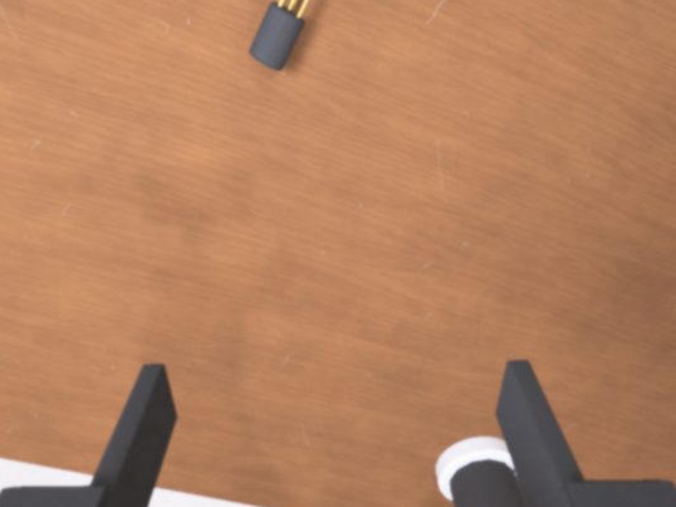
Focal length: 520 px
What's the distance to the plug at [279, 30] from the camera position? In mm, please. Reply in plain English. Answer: About 316 millimetres from the camera.
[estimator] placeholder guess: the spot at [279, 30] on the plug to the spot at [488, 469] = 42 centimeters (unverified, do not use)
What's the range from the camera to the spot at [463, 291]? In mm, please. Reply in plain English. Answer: The depth is 450 millimetres.
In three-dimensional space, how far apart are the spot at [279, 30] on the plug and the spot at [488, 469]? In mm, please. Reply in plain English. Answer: Roughly 449 millimetres in a straight line.
